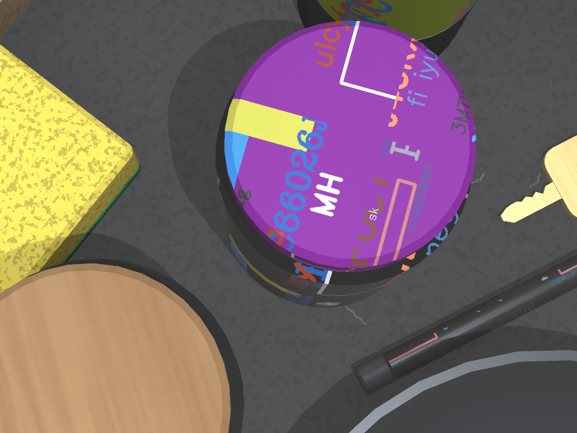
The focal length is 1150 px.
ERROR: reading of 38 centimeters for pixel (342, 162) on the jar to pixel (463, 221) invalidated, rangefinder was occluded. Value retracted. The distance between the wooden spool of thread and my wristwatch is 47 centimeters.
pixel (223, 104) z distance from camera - 39.8 centimeters
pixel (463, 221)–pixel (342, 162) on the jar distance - 12.2 centimeters
